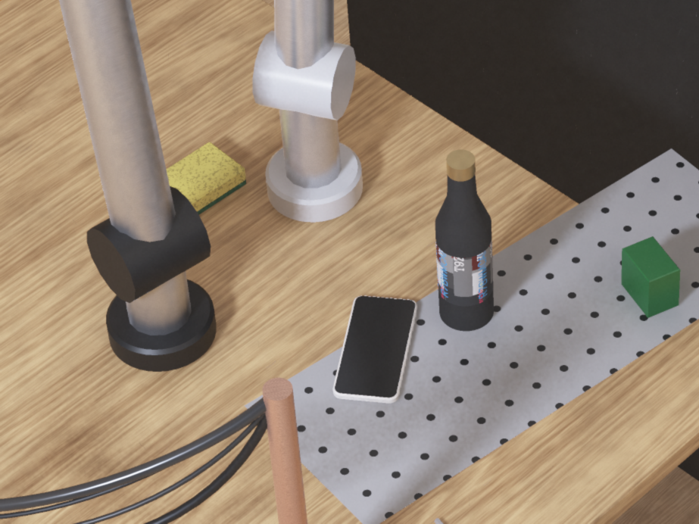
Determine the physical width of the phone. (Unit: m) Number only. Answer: 0.07
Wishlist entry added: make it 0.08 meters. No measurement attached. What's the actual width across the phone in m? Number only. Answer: 0.07
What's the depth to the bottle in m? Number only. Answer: 2.86
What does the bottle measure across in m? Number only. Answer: 0.06
